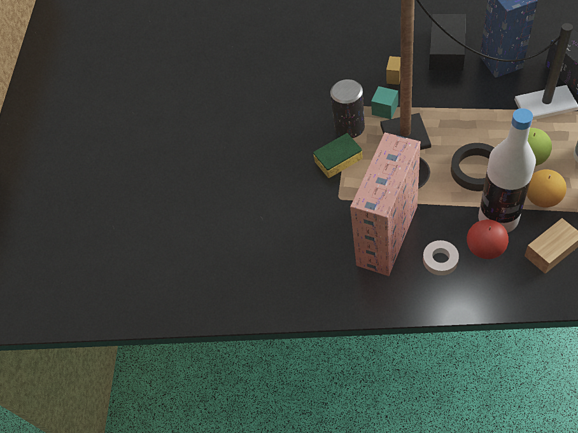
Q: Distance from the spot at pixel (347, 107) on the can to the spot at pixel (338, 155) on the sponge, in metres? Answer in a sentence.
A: I get 0.1m.
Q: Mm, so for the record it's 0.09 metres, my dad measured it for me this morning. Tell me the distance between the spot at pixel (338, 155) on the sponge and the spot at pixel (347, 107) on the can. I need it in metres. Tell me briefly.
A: From what you told me, 0.09m.
